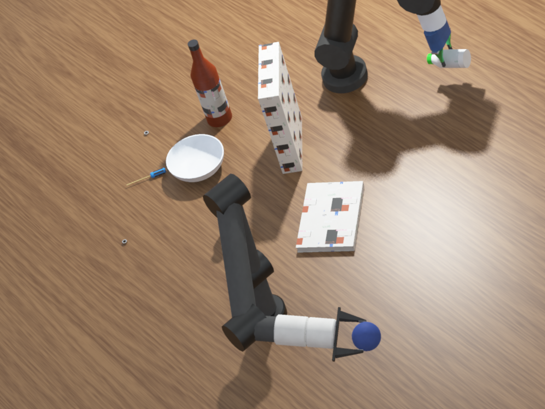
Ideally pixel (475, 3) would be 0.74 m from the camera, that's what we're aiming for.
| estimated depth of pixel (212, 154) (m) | 4.48 |
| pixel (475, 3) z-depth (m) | 4.67 |
